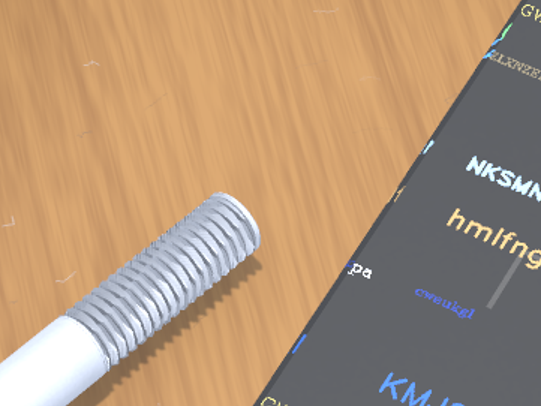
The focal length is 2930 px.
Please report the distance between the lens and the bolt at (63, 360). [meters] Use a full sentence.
The camera sees the bolt at (63, 360) at a depth of 0.456 m.
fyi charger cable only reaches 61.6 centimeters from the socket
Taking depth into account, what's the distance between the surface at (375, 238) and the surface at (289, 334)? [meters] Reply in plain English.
Straight-line distance, the surface at (375, 238) to the surface at (289, 334): 0.209 m.
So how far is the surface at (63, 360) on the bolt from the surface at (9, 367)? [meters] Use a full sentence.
The vector from the surface at (63, 360) on the bolt to the surface at (9, 367) has a length of 0.009 m.
